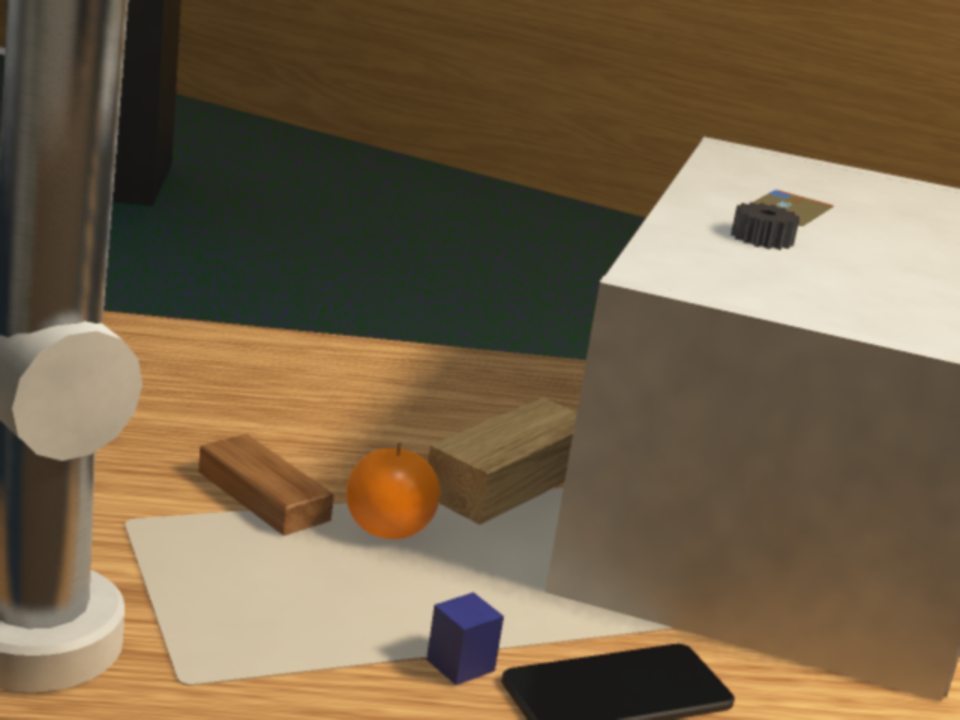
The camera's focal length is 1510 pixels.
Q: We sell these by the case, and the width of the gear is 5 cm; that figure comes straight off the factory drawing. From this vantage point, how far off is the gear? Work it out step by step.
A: Physical size ≈ 5.0 cm, as given
Edges: (733, 219), (796, 233)
Size in the image = √((796 - 733)² + (233 - 219)²) = 65 px
Depth = focal length · physical size / size in the image = 1510 · 5.0 / 65 = 116.2 cm
